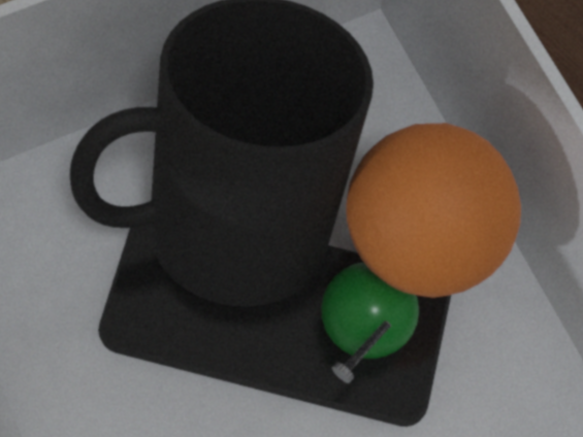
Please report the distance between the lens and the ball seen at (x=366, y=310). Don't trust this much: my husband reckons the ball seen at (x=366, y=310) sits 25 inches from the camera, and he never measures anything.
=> The range from the camera to the ball seen at (x=366, y=310) is 18.3 inches.
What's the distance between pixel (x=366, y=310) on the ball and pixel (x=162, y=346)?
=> From pixel (x=366, y=310) on the ball to pixel (x=162, y=346) it is 3.9 inches.
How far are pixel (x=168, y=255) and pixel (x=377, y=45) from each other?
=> The vector from pixel (x=168, y=255) to pixel (x=377, y=45) has a length of 6.6 inches.
